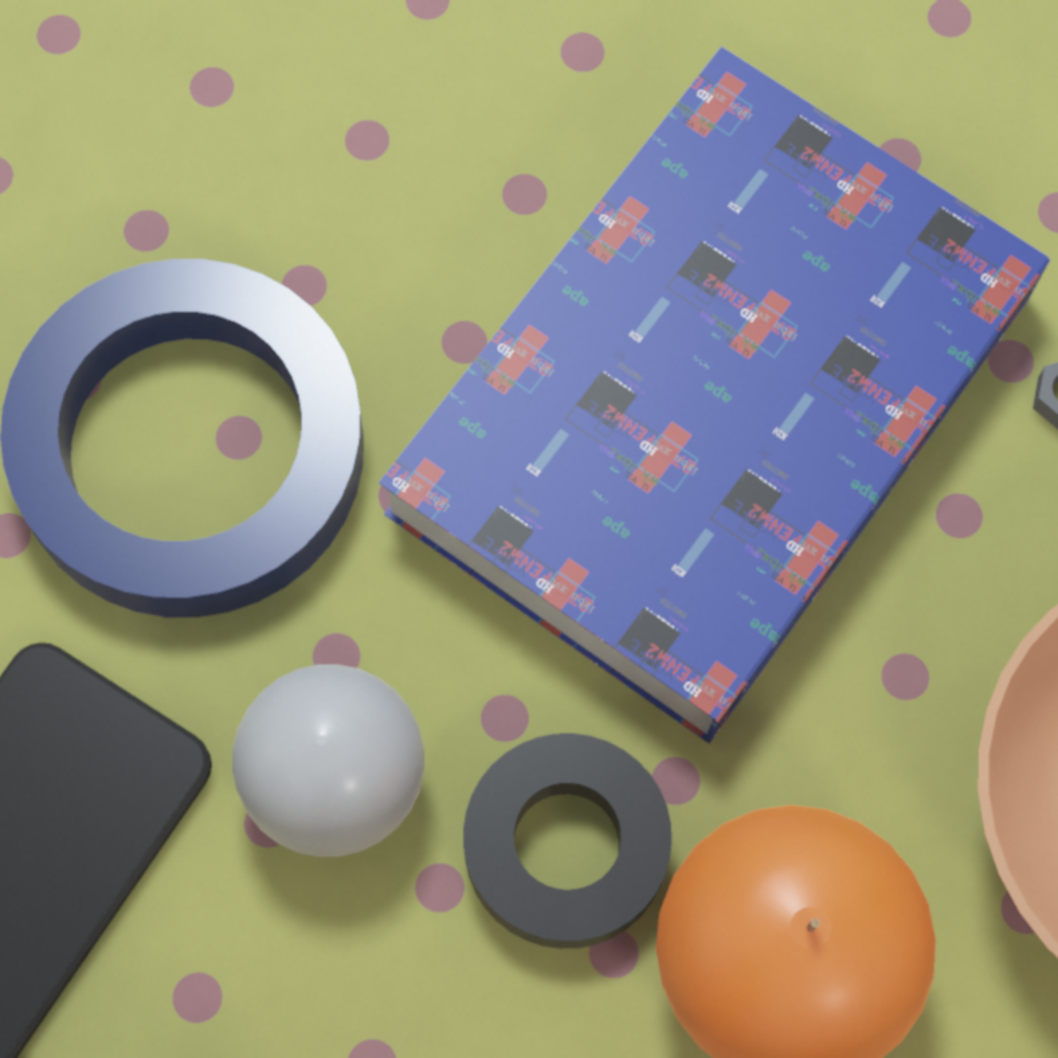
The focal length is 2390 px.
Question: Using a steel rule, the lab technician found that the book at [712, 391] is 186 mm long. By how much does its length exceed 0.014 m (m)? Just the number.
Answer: 0.172

